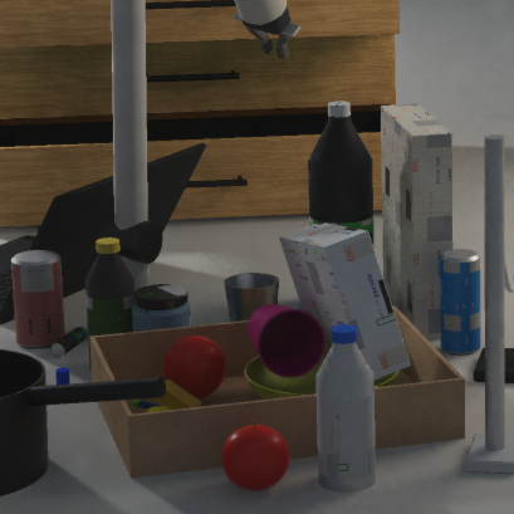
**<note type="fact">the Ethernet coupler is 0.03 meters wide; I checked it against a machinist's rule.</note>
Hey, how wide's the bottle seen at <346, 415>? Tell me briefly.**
The true width of the bottle seen at <346, 415> is 0.06 meters.

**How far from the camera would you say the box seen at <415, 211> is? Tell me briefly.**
The distance from the camera to the box seen at <415, 211> is 2.87 meters.

